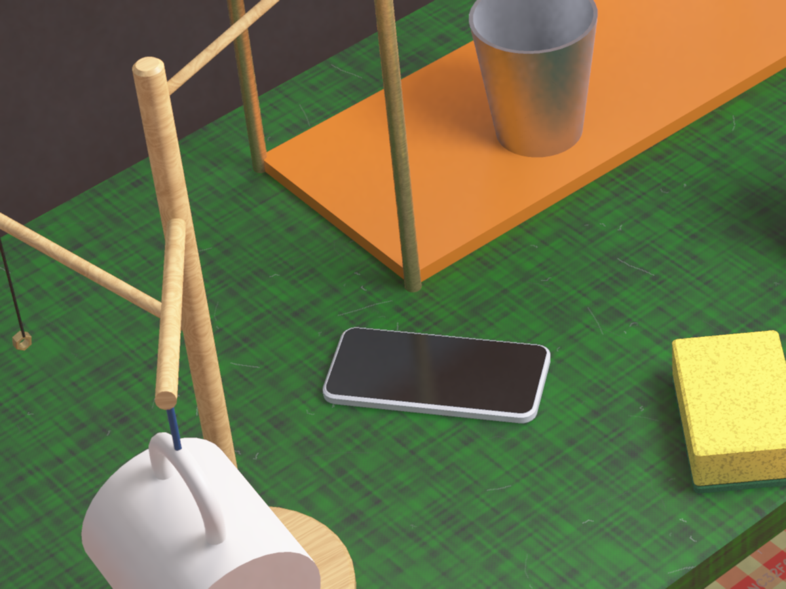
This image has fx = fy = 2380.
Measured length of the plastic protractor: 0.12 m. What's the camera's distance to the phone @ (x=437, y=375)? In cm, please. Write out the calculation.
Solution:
Real size ≈ 14.2 cm
Edge pixels: (331, 364), (543, 385)
Size in the image = √((543 − 331)² + (385 − 364)²) = 213 px
Depth = focal length × real size ÷ size in the image = 2380 × 14.2 ÷ 213 = 158.7 cm
